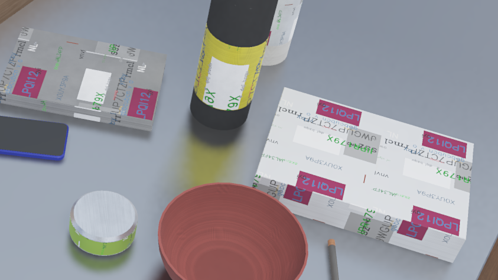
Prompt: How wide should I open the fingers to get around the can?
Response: approx. 8.4 cm

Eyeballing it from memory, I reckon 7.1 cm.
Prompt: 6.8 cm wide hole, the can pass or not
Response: no

